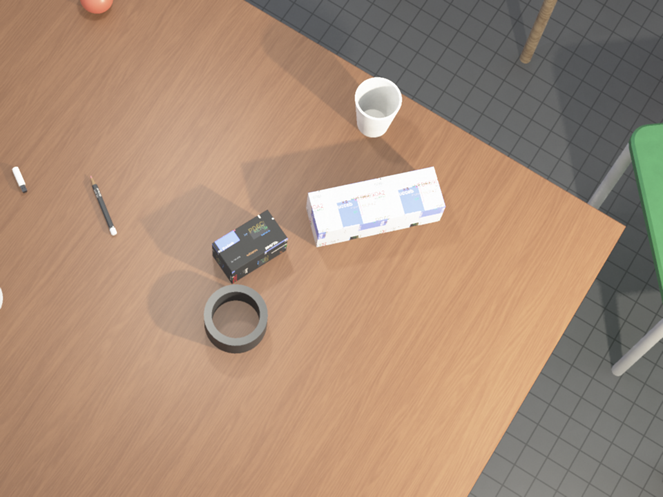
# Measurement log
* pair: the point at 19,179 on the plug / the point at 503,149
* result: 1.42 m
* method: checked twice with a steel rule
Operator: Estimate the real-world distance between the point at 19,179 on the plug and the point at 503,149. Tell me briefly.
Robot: Based on your figure, 1.42 m.
